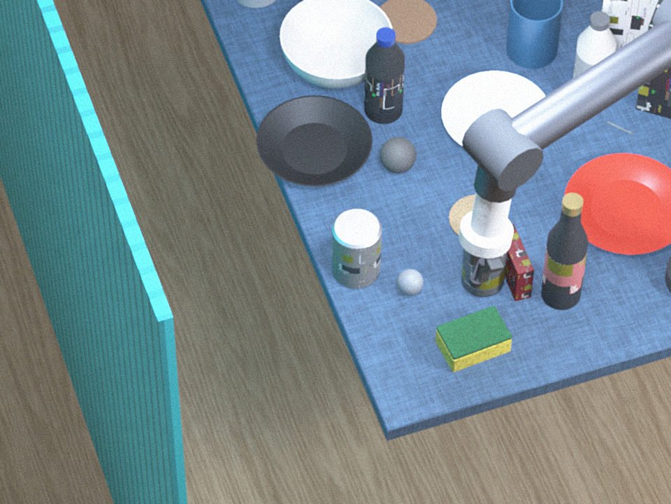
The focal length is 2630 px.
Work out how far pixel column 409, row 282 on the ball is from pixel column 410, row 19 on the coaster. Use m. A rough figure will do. Looks like 0.5 m.
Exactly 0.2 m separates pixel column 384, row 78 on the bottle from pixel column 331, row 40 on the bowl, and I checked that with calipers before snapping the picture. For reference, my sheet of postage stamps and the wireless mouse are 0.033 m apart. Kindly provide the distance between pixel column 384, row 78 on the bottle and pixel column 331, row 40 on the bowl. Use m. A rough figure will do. You said it's 0.2 m.
